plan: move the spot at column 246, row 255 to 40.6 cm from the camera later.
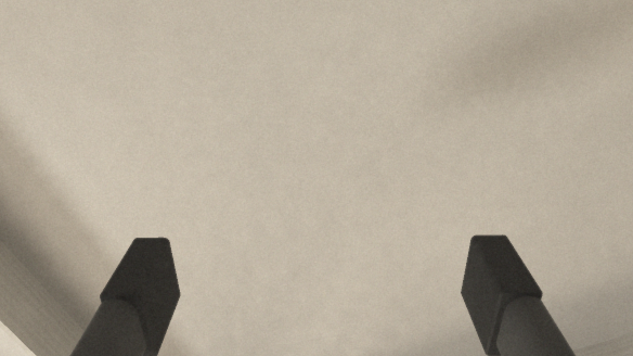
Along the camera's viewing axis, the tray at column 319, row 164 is 17.8 cm out.
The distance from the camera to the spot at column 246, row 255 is 19.9 cm.
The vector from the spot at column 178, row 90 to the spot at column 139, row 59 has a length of 1.7 cm.
